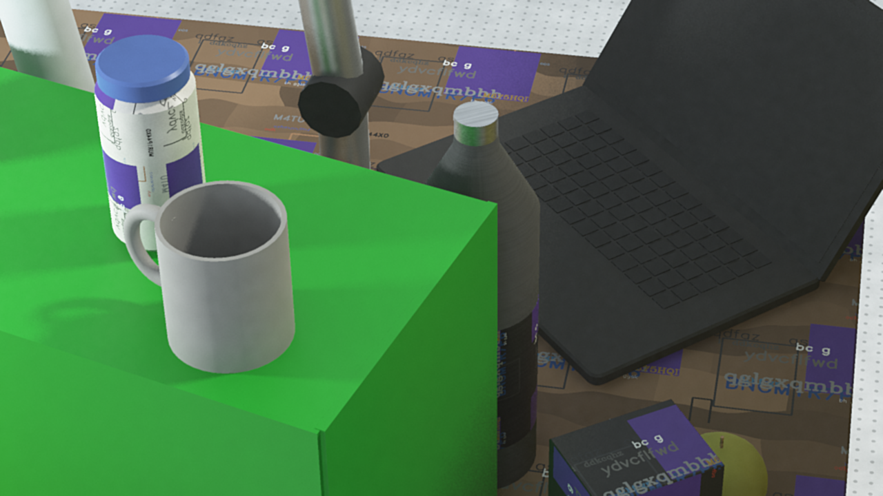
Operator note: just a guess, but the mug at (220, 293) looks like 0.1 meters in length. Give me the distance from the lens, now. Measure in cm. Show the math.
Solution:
True span: about 11.5 cm
Endpoints: (192, 187), (254, 369)
Span in the image = sqrt((254 - 192)^2 + (369 - 187)^2) = 192 px
Focal length: about 2220 px
Distance = focal length * true span / span in the image = 2220 * 11.5 / 192 = 133.0 cm
